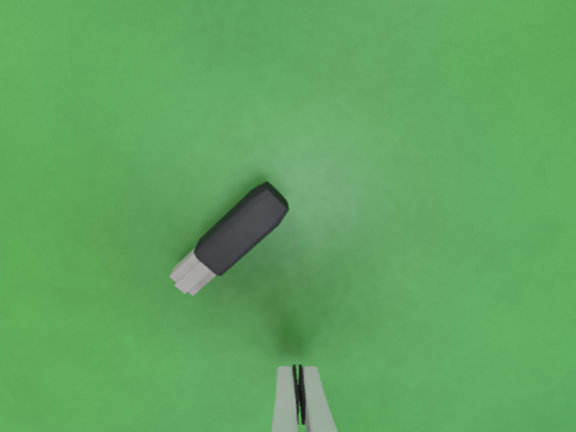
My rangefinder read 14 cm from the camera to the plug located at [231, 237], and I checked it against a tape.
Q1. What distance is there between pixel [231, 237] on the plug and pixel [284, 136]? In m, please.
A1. Roughly 0.049 m

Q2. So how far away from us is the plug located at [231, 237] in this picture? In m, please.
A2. 0.14 m

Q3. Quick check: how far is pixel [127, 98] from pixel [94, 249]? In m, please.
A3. Roughly 0.075 m

